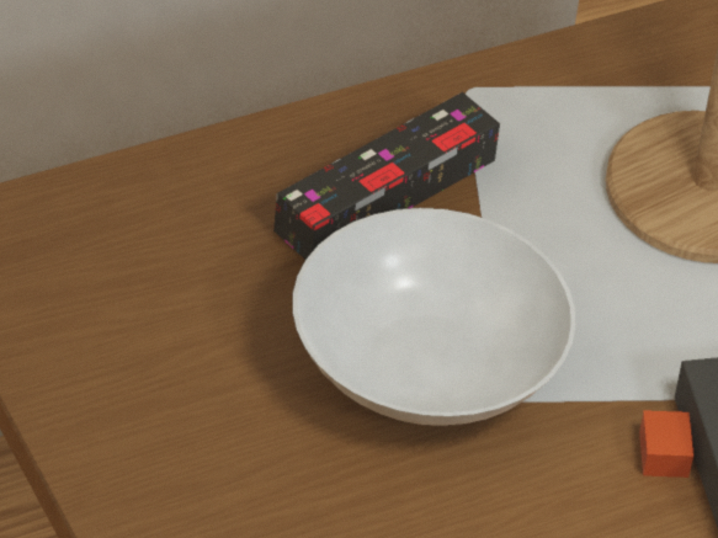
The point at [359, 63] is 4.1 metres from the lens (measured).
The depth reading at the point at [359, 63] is 4.1 metres.
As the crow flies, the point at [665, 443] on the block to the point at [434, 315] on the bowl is 0.25 metres.
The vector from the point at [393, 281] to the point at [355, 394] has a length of 0.19 metres.
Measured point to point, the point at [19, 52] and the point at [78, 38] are 0.07 metres apart.
